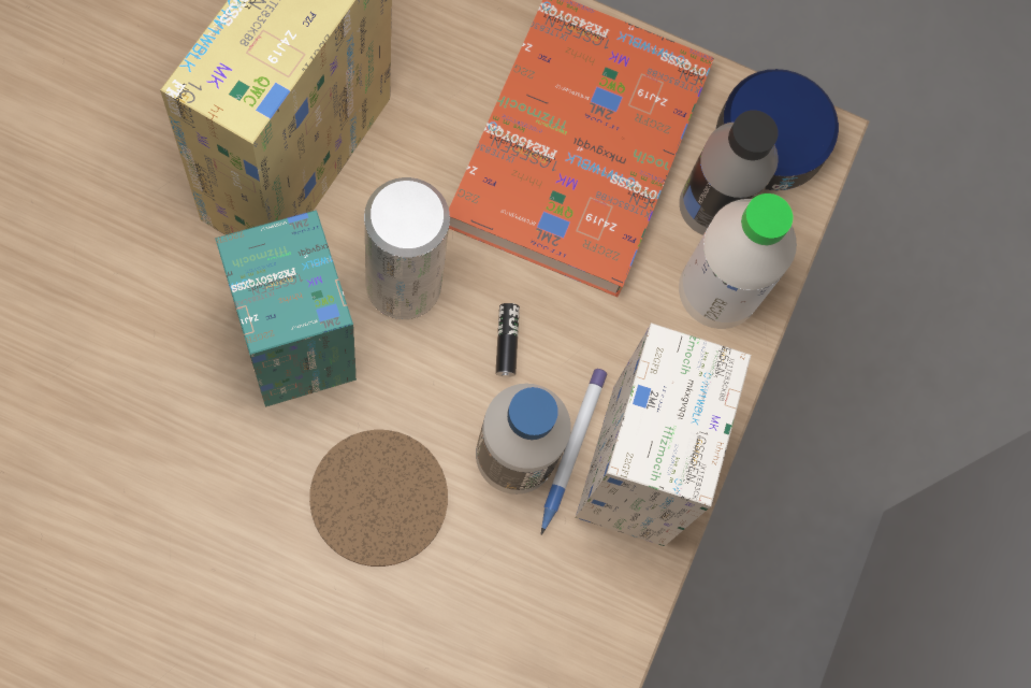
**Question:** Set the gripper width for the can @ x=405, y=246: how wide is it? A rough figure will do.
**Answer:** Roughly 5 cm.

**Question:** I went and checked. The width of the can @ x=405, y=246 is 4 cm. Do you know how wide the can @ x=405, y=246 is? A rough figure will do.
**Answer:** 4 cm.

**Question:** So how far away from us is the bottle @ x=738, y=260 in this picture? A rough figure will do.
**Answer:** Roughly 74 cm.

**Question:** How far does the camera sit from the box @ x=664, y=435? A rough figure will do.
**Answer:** Roughly 68 cm.

